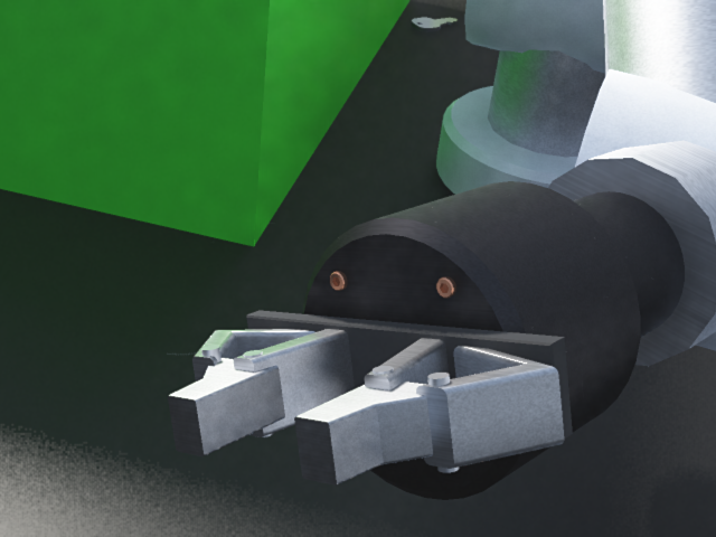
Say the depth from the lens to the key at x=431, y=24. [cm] 83.3 cm
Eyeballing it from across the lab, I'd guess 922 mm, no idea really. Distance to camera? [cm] 83.3 cm
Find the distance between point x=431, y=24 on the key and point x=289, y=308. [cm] 37.4 cm
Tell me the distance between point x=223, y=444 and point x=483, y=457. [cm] 6.1 cm
